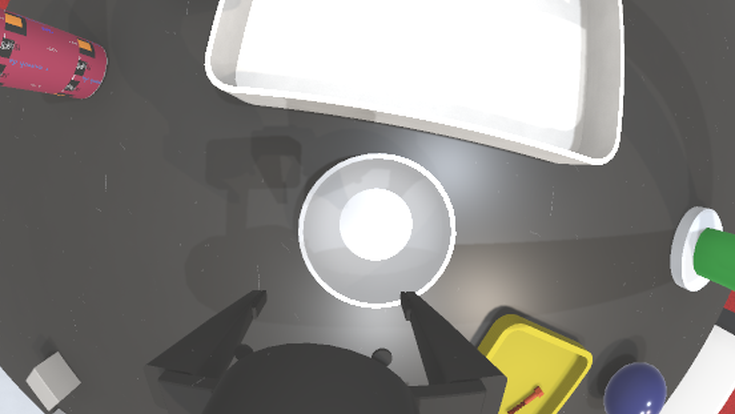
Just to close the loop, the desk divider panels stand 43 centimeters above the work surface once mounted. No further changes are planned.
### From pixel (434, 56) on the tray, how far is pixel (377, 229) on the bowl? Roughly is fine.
It comes to 13 centimeters.

